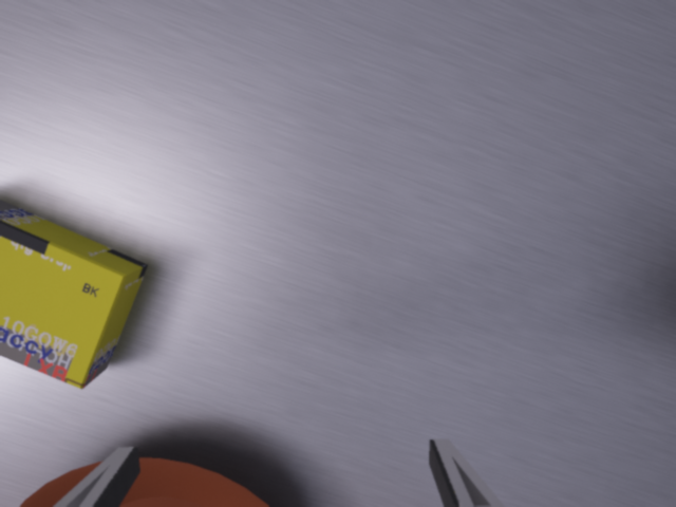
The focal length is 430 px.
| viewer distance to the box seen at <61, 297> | 17.1 centimeters. |
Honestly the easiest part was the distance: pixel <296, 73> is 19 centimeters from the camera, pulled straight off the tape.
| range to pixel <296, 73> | 19 centimeters. |
